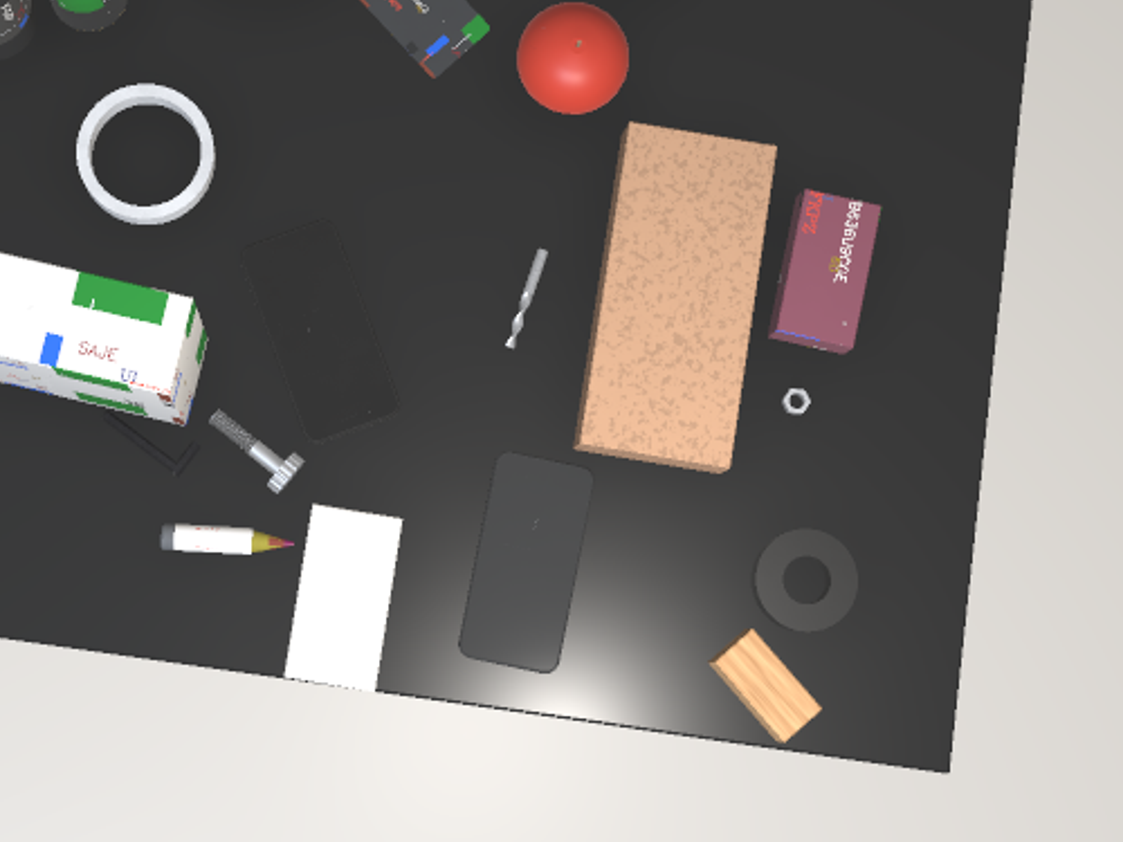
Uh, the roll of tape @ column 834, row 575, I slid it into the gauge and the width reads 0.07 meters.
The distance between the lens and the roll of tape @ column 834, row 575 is 1.75 meters.
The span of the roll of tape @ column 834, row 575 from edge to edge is 0.07 meters.
